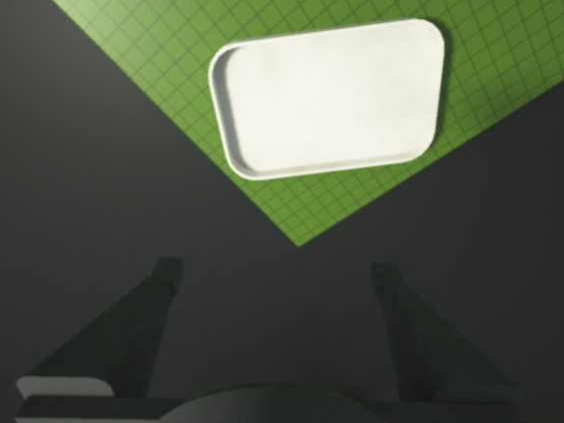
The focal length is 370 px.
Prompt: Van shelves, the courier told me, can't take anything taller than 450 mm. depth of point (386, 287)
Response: Point (386, 287) sits 125 mm from the camera.

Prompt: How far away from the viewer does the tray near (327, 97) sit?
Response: Along the camera's viewing axis, the tray near (327, 97) is 354 mm out.

